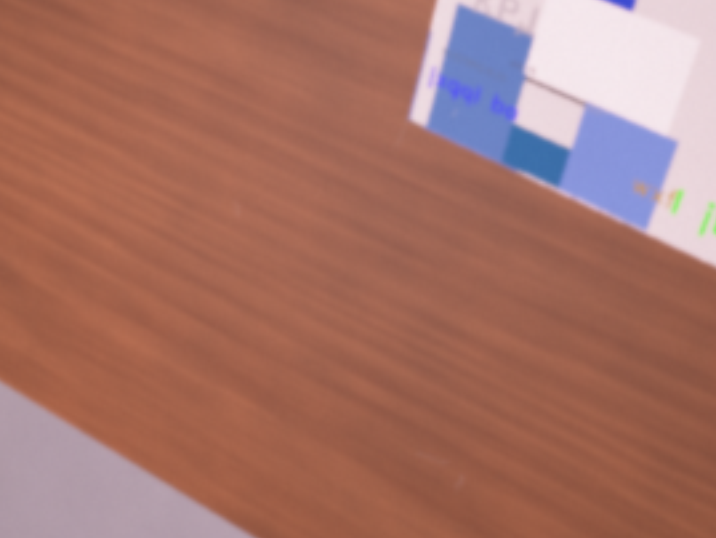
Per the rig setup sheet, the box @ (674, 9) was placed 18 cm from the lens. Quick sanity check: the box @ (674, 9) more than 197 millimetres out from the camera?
No
